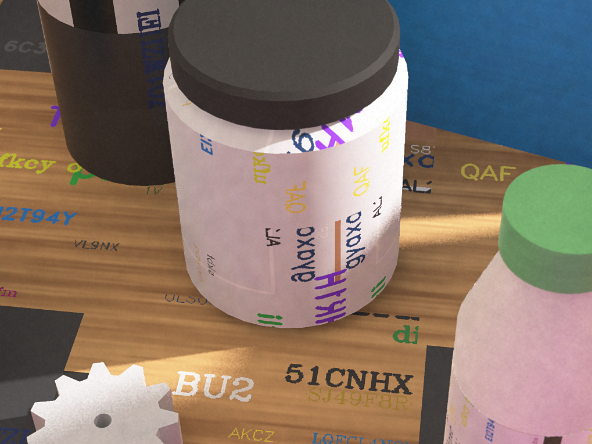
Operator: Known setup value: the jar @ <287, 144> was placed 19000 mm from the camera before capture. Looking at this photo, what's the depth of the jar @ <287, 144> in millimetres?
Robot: Roughly 373 mm. The 19000 mm figure must have the wrong number or unit.
